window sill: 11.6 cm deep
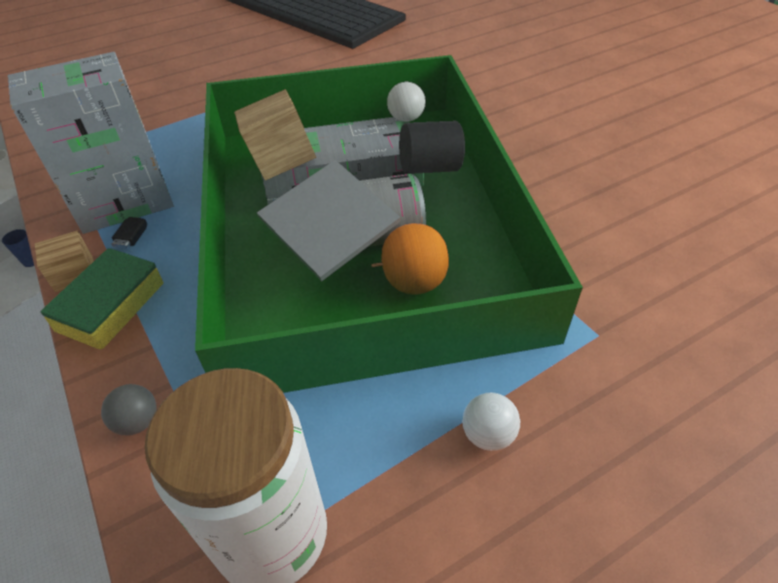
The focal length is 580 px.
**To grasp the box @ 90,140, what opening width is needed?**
10 cm

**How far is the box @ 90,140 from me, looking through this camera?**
55.8 cm

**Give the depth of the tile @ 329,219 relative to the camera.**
52.3 cm

